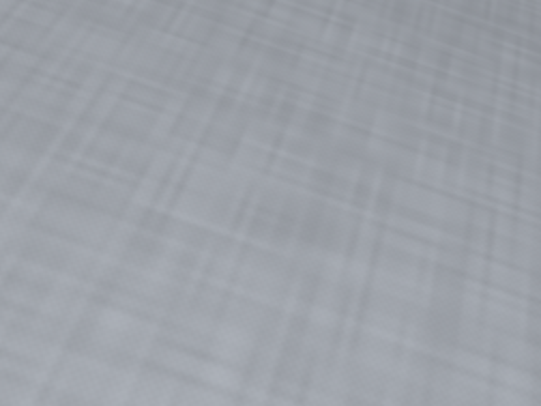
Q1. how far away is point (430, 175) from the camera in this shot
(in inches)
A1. 11

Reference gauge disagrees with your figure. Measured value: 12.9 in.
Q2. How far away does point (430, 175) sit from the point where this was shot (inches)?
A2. 12.9

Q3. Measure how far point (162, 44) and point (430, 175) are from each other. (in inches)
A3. 5.4

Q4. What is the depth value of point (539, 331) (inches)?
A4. 11.3

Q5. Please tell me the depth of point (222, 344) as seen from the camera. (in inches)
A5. 10.1

